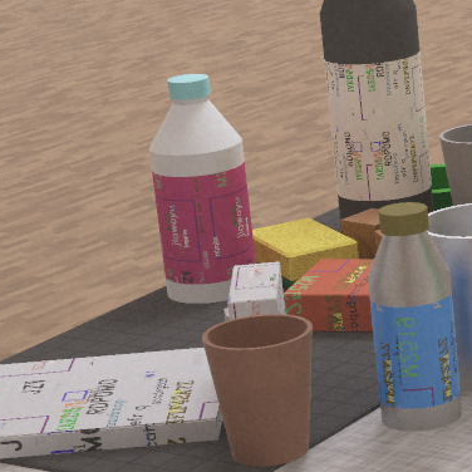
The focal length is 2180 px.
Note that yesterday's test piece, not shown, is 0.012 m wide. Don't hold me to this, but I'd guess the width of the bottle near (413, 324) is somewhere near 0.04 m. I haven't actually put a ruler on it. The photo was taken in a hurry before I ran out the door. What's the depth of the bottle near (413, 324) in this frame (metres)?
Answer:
1.33 m
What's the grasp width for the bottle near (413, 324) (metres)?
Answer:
0.05 m
